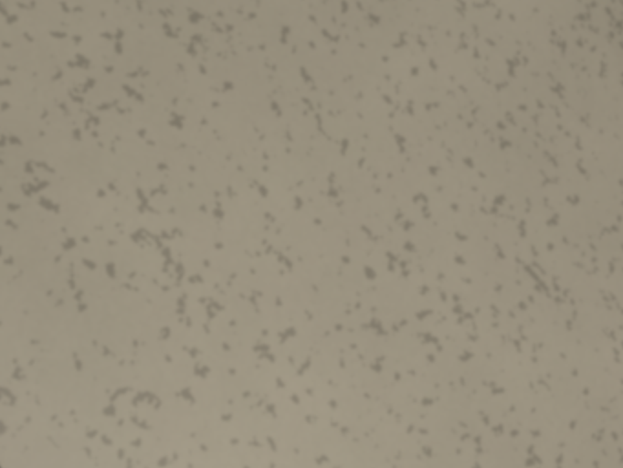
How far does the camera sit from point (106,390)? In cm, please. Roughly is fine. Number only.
12
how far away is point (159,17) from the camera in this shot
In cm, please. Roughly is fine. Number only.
14
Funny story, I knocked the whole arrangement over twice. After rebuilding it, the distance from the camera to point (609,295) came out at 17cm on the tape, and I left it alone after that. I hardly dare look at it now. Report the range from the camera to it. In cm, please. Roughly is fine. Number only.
17
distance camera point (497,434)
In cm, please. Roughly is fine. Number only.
15
